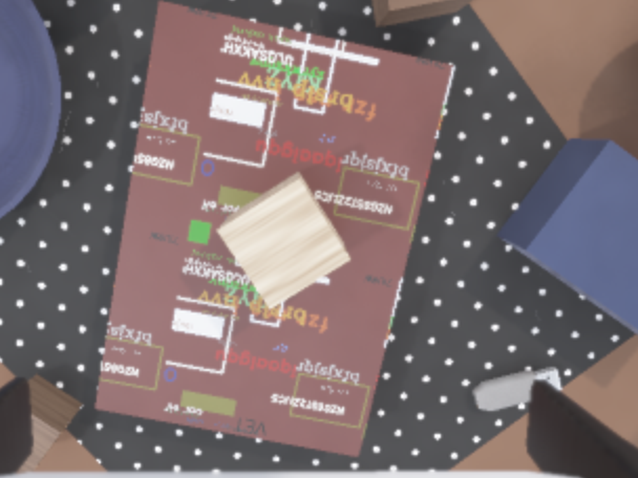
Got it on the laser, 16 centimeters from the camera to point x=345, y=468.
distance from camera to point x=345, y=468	16 centimeters.
